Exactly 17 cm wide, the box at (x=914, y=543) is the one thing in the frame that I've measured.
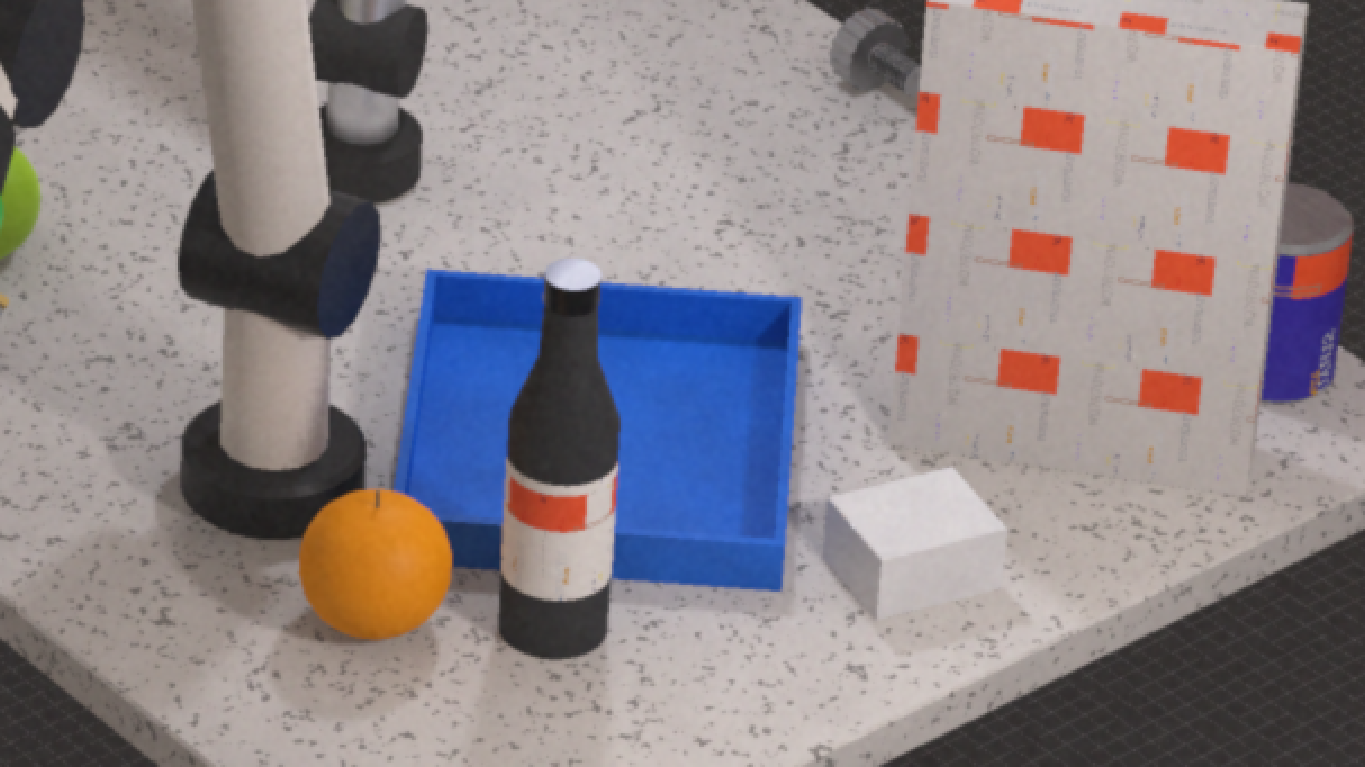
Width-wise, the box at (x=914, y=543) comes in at 17 cm.
